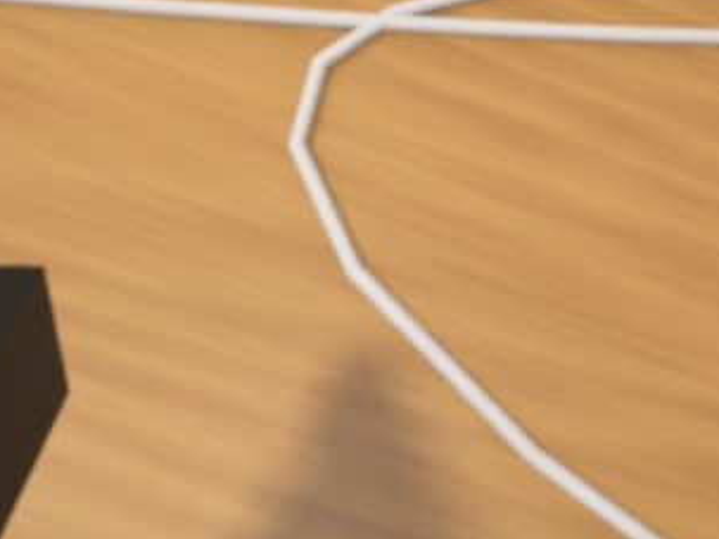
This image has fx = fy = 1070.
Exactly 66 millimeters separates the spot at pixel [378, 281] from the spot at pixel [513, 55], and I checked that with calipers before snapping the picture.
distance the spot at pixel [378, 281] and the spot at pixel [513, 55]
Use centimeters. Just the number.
6.6
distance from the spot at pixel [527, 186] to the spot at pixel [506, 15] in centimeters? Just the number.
4.5
